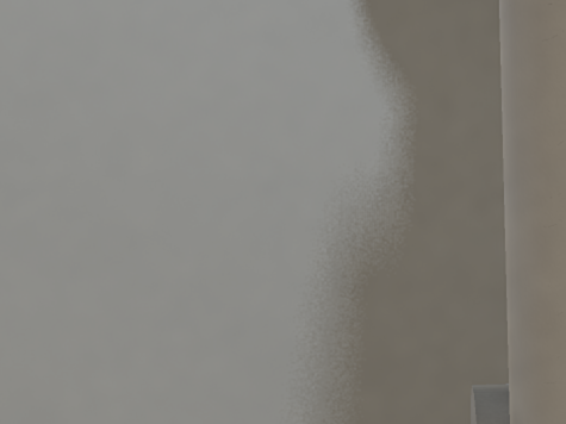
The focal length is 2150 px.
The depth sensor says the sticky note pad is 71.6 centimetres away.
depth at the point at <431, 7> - 62.2 centimetres
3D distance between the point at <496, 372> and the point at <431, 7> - 10.7 centimetres
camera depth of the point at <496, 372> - 60.9 centimetres
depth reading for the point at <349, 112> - 62 centimetres
